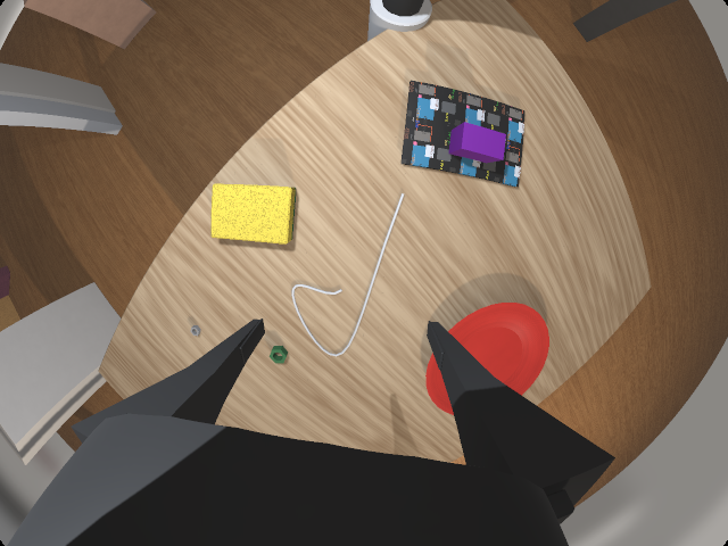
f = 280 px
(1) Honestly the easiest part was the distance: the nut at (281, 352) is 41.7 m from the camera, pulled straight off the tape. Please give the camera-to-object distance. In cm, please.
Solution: That 41.7 m doesn't fit this picture. I'd estimate 41.7cm.
